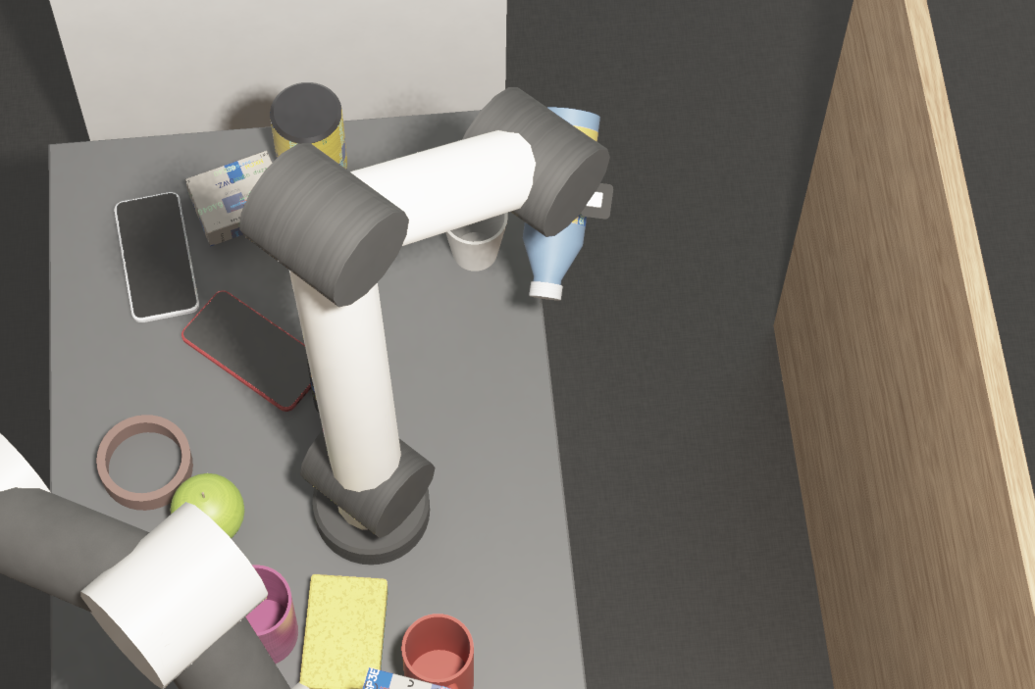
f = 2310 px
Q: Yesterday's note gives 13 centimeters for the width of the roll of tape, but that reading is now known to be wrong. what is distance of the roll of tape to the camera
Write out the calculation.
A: Physical span ≈ 9.5 cm
Opposite edges: (100, 475), (190, 449)
Apparent span = √((190 − 100)² + (475 − 449)²) = 94 px
Depth = focal length × physical span / apparent span = 2310 × 9.5 / 94 = 233.5 cm
